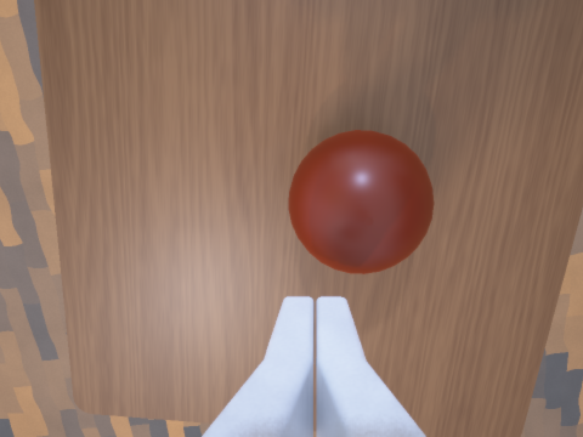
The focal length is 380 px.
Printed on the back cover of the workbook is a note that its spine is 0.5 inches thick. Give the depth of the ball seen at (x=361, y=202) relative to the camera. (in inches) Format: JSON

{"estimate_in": 4.9}

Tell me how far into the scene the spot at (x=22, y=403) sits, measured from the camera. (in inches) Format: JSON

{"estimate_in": 8.8}

